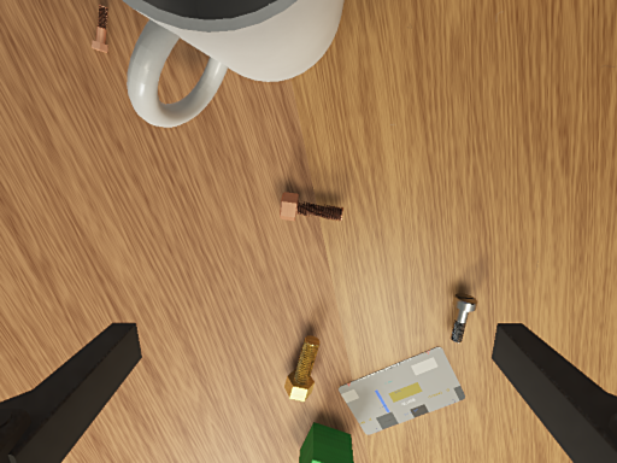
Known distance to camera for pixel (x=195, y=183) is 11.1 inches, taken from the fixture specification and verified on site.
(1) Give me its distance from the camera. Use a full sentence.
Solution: The distance from the camera to pixel (x=195, y=183) is 11.1 inches.
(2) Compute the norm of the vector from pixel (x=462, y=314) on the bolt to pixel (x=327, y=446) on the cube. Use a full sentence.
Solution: The Euclidean distance from pixel (x=462, y=314) on the bolt to pixel (x=327, y=446) on the cube measures 7.2 inches.
